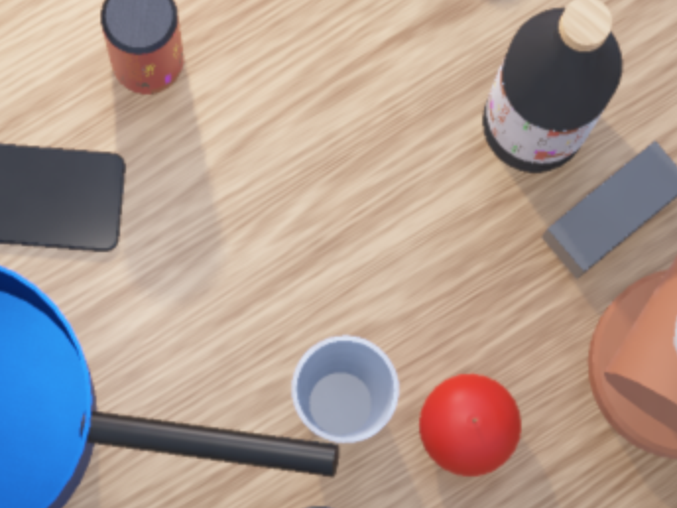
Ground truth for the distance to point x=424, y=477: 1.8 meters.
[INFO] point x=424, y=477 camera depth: 1.8 meters
